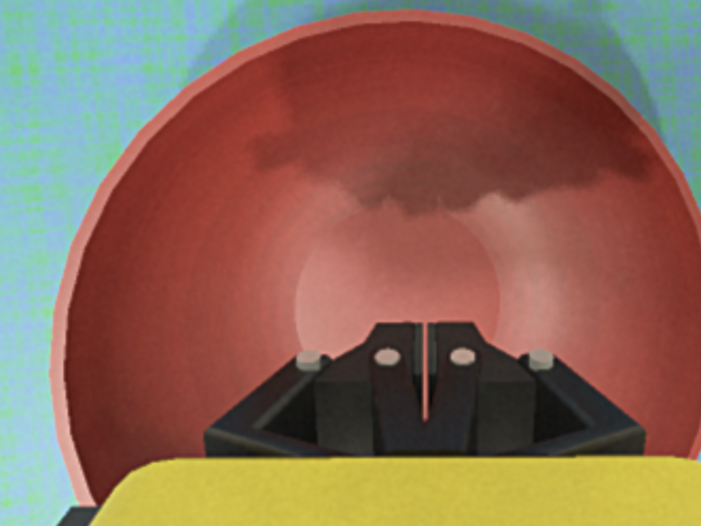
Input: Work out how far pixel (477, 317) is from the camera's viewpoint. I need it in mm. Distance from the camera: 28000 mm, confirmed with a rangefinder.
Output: Roughly 188 mm. The 28000 mm figure must have the wrong number or unit.
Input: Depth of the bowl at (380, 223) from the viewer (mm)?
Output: 183 mm.
